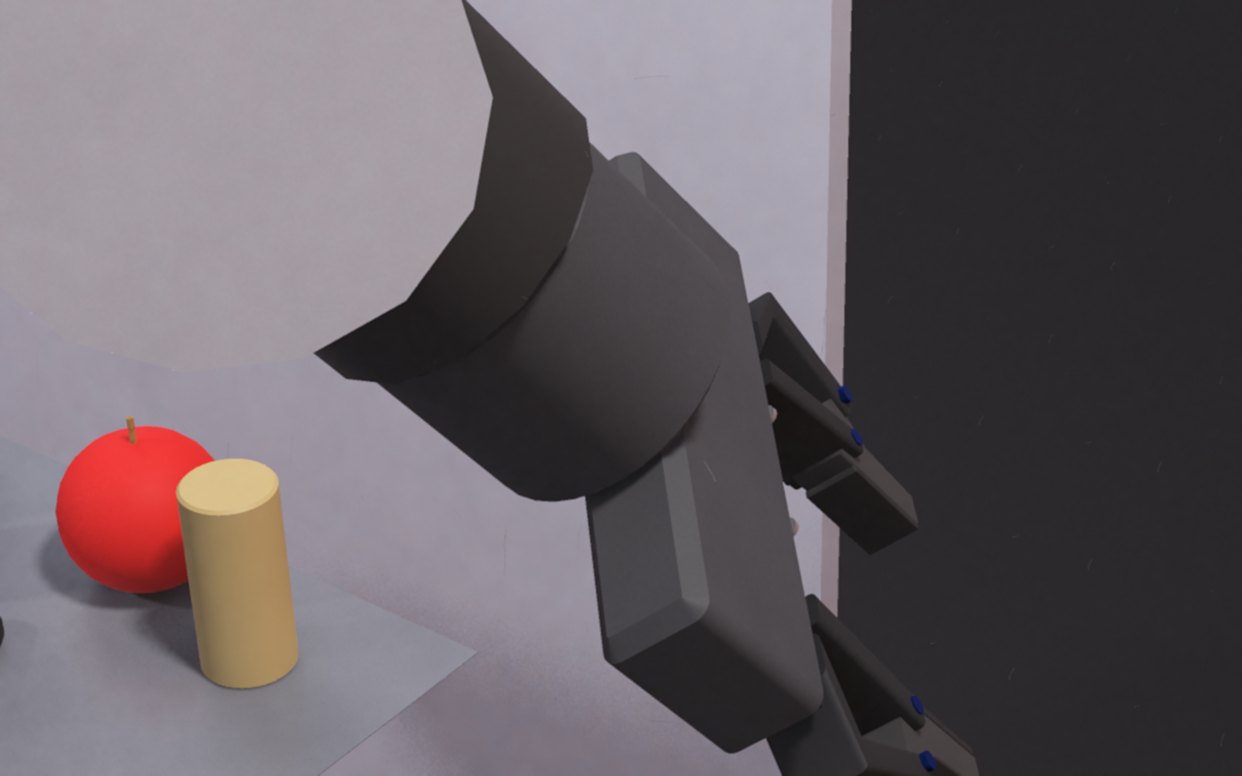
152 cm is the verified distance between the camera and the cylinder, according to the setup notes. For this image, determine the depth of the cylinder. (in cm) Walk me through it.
Depth = 152.0 cm, as given
Answer: 152.0 cm
